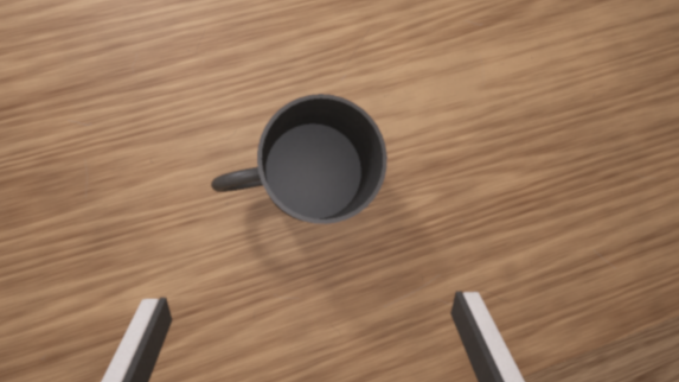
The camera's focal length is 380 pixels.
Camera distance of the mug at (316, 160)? 333 millimetres
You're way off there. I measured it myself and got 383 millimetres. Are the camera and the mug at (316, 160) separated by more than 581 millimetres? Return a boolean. False
